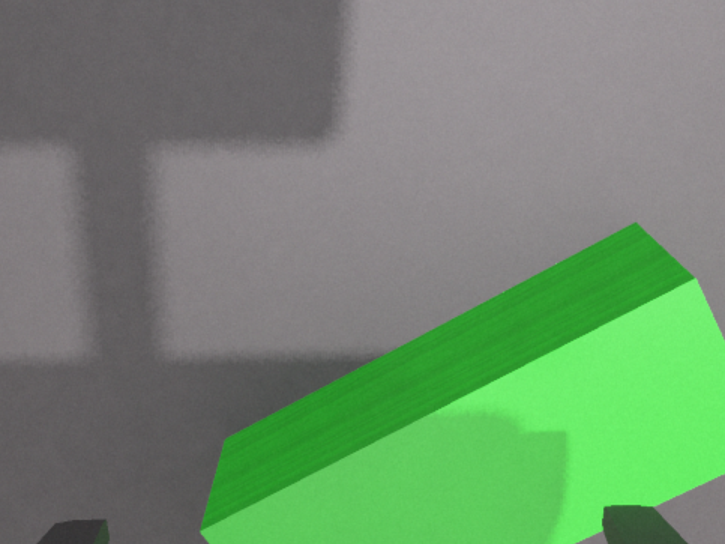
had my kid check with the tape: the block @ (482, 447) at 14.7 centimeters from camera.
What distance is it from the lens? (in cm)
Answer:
14.7 centimeters
